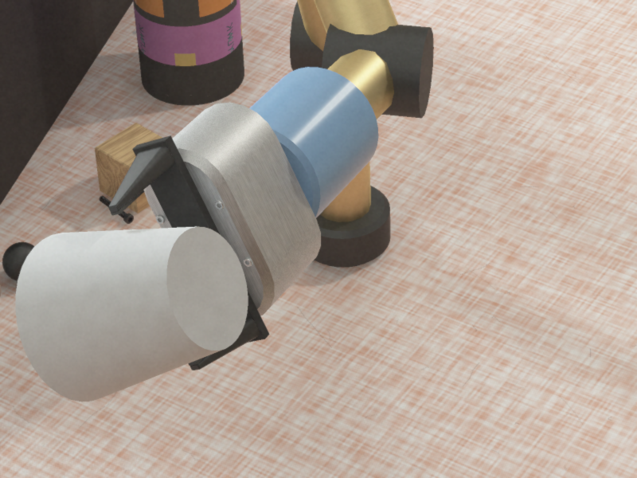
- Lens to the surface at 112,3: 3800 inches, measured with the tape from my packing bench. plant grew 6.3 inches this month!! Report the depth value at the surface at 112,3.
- 3800 inches can't be right. It looks like about 70.9 inches.
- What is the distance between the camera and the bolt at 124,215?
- ~63.1 inches
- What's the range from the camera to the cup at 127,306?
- ~38.7 inches
